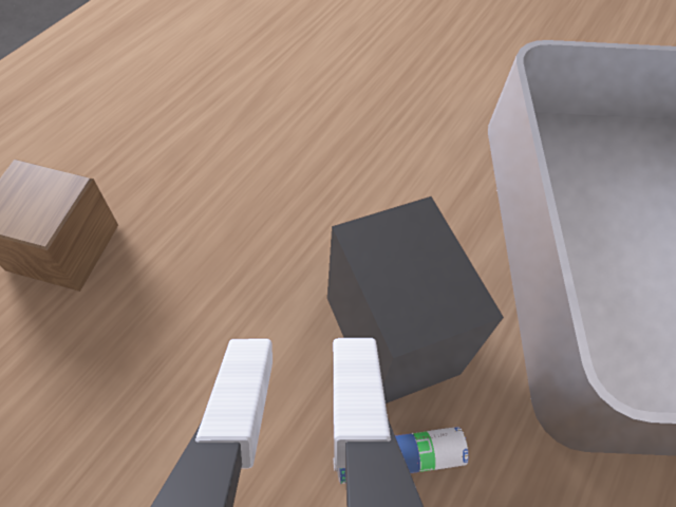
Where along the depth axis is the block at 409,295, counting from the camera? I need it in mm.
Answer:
Approximately 186 millimeters.
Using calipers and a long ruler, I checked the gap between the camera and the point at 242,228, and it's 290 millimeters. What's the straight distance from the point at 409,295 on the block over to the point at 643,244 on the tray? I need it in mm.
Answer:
Approximately 168 millimeters.
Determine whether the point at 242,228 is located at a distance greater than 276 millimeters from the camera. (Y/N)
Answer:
Y.
